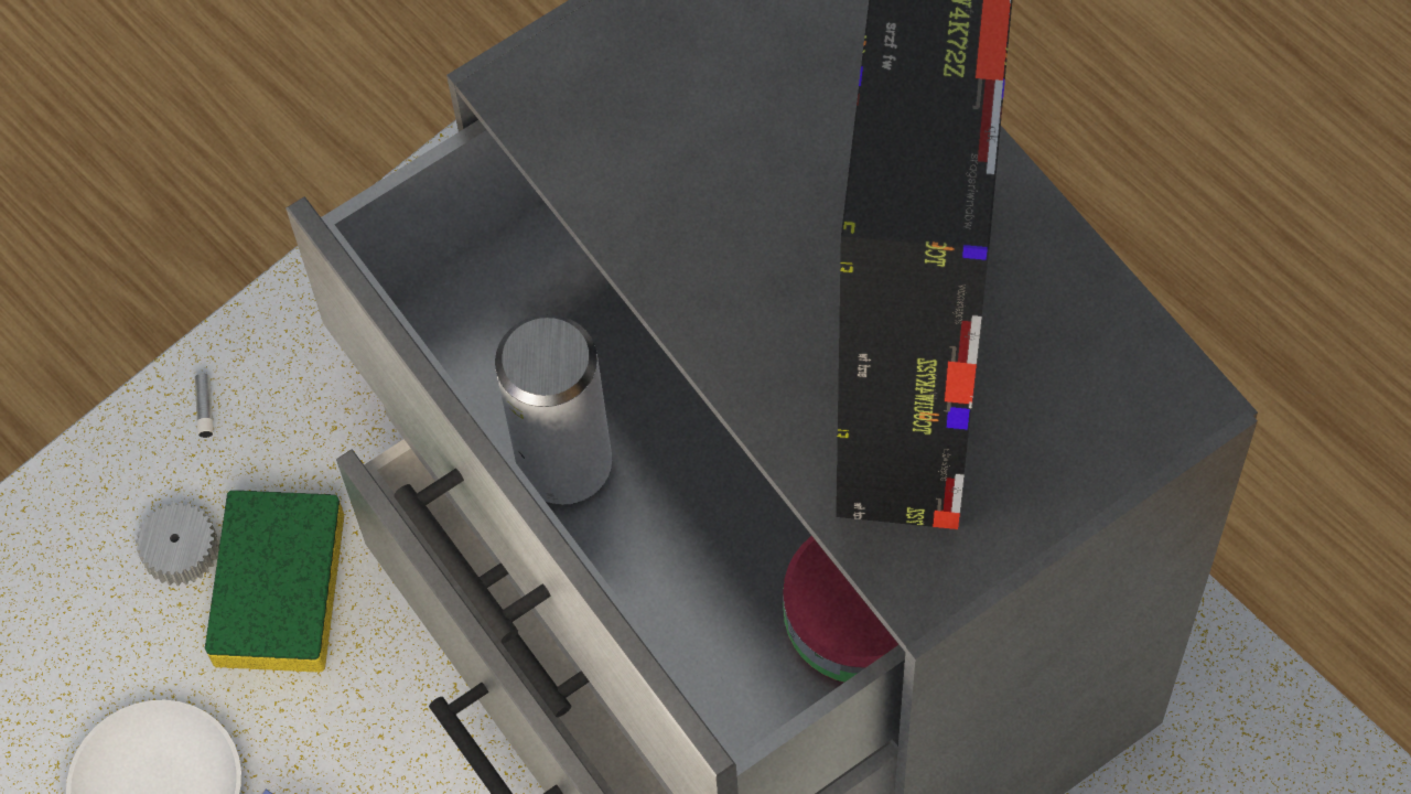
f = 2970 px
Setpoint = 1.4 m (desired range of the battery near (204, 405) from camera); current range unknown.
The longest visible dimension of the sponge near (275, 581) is 0.12 m.
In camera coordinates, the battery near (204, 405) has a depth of 2.01 m.
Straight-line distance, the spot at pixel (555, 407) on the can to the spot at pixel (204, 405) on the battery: 0.55 m.
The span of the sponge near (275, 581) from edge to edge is 0.08 m.
